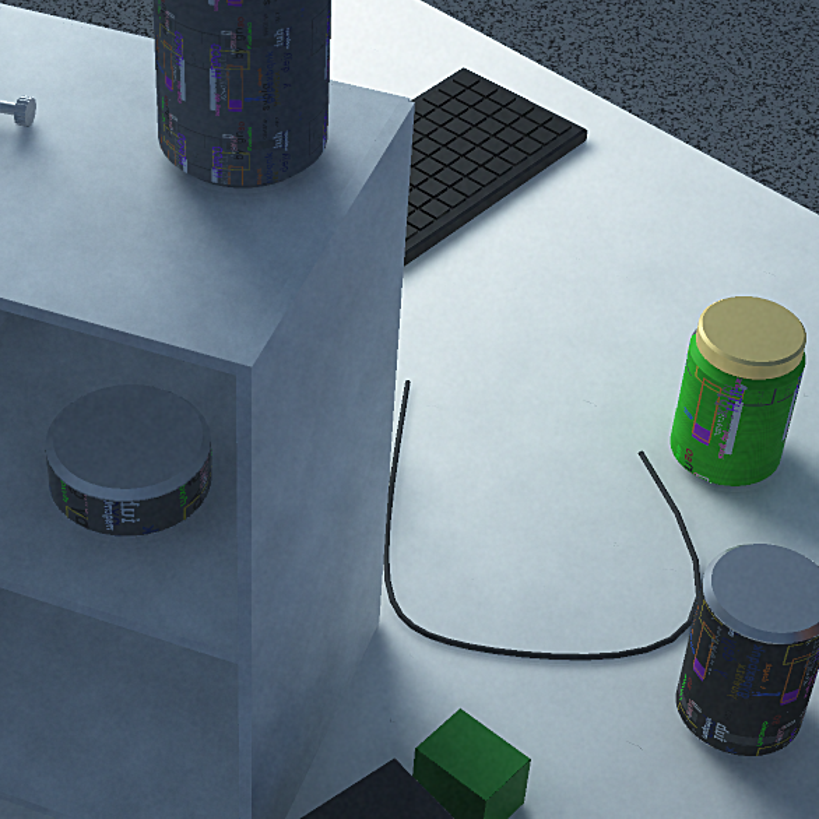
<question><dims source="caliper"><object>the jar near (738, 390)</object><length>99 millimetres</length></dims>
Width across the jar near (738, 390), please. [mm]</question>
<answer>58</answer>
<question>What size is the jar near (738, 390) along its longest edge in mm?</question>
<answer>99</answer>
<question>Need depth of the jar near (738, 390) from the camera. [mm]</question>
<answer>978</answer>
